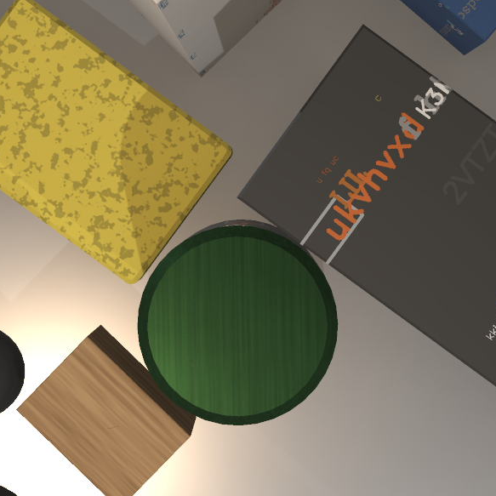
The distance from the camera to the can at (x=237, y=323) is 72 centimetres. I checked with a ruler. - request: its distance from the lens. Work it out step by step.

Depth ≈ 72.0 cm (from the question)
No estimate is needed, so the answer is 72.0 cm.
